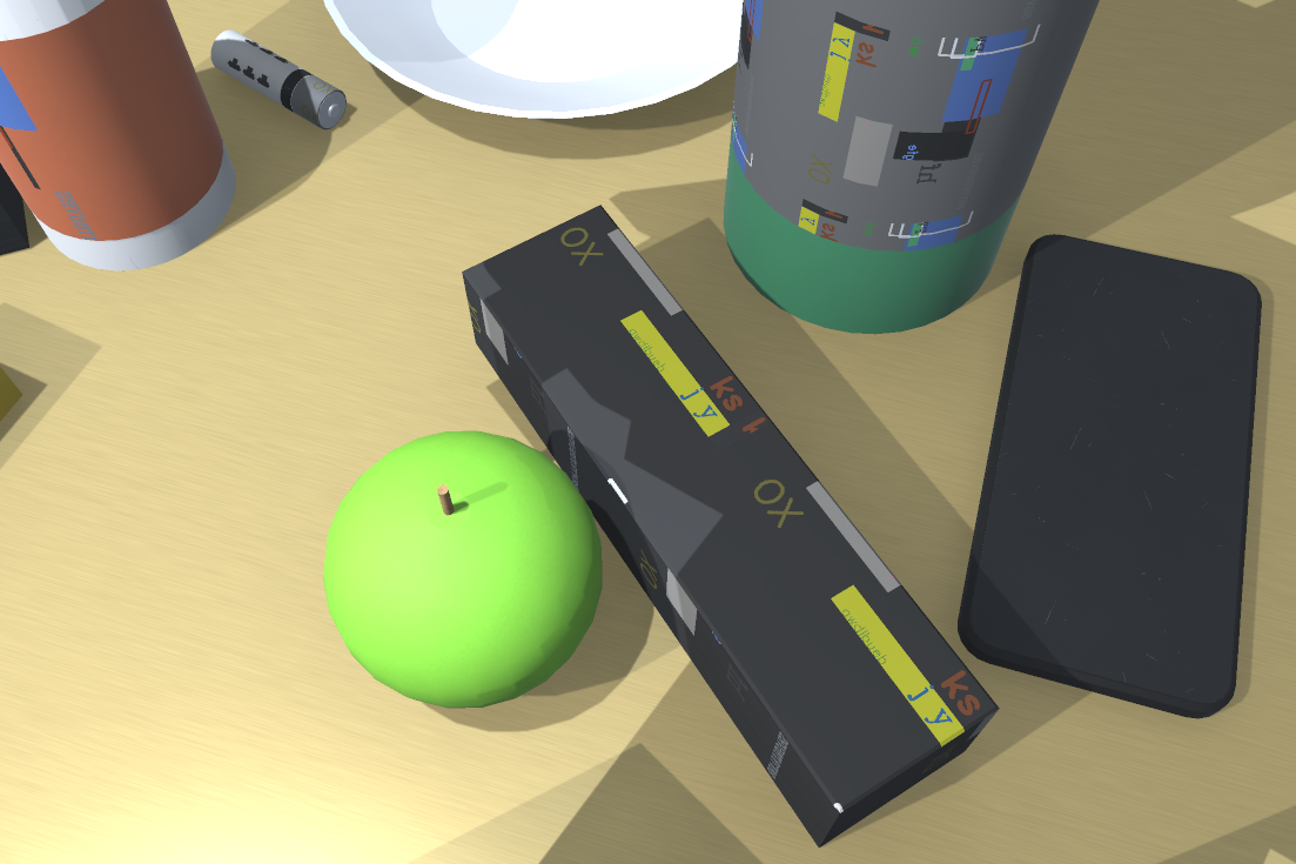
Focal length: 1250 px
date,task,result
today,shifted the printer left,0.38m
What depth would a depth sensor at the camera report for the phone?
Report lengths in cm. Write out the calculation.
Physical span ≈ 7.0 cm
Edges: (989, 451), (1248, 499)
Span in pixels = √((1248 - 989)² + (499 - 451)²) = 263 px
Distance = focal length × physical span / span in pixels = 1250 × 7.0 / 263 = 33.3 cm
